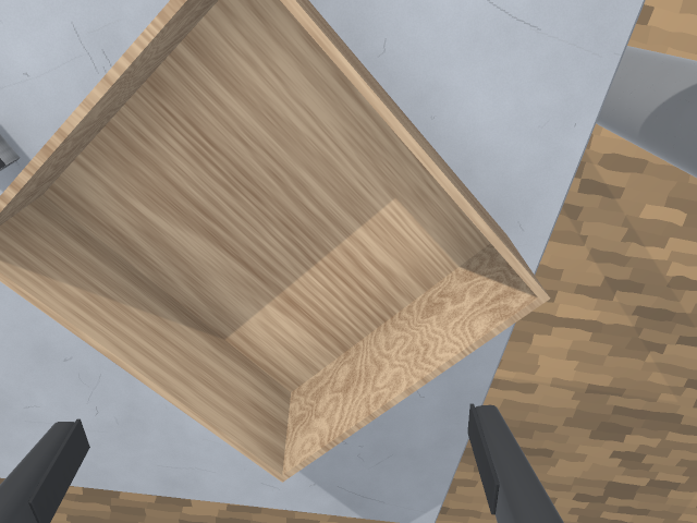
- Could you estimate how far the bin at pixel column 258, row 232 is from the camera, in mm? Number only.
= 315
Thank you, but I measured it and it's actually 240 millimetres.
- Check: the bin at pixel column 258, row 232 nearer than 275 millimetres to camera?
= Yes
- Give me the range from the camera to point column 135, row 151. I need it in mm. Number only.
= 222
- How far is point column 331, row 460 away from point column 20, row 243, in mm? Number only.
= 196
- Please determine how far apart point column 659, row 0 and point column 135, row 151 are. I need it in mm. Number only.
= 942
